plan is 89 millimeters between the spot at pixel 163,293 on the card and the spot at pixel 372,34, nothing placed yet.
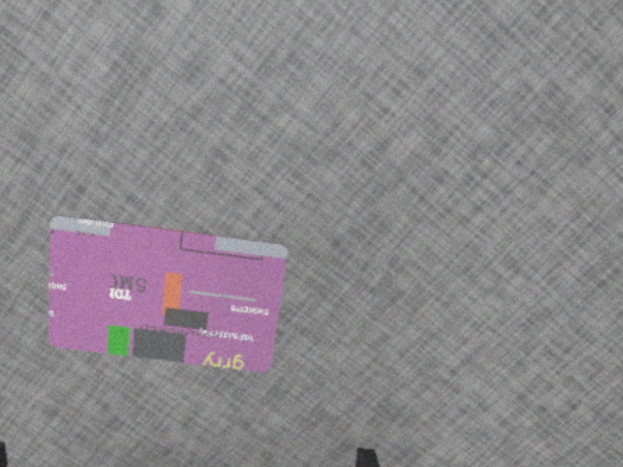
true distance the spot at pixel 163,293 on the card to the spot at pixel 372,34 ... 119 millimeters
